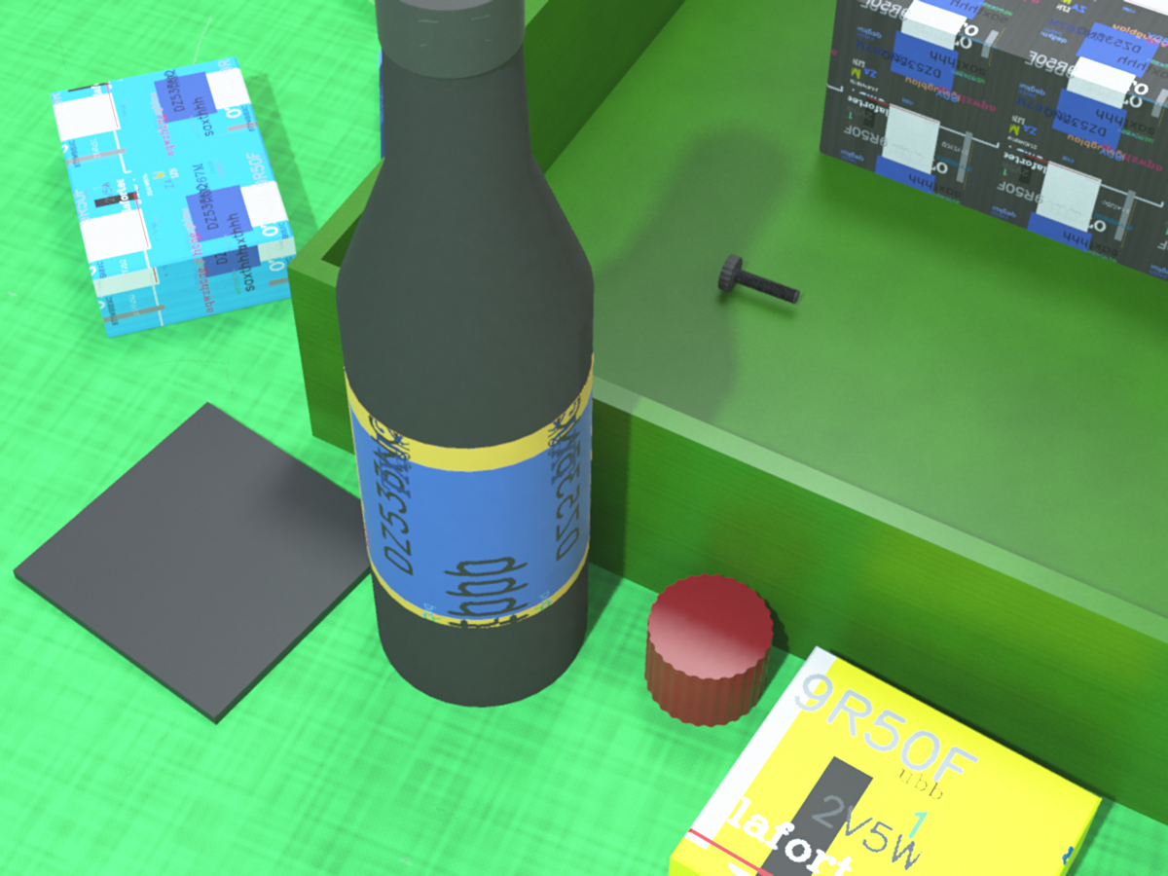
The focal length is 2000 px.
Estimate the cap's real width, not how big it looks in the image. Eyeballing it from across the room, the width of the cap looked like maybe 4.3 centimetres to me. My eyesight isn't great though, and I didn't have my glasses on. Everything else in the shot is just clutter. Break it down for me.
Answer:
Depth ≈ 53.7 cm
Opposite edges: (647, 646), (769, 654)
Span in pixels = √((769 - 647)² + (654 - 646)²) = 122 px
Actual span = depth · span in pixels / focal length = 53.7 · 122 / 2000 = 3.3 cm
